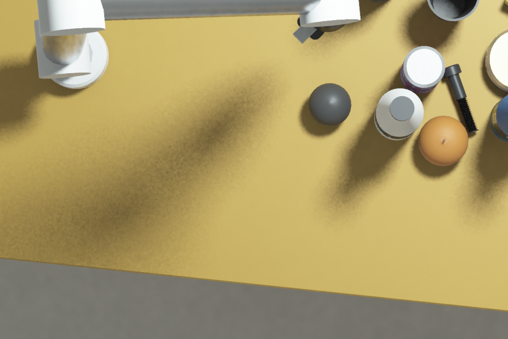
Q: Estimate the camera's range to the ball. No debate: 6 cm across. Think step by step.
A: True span = 6.0 cm, as given
Edge pixels: (308, 104), (351, 104)
Apparent span = 351 - 308 = 43 px
Focal length ~ 2220 px
Depth = focal length * true span / apparent span = 2220 * 6.0 / 43 = 309.8 cm
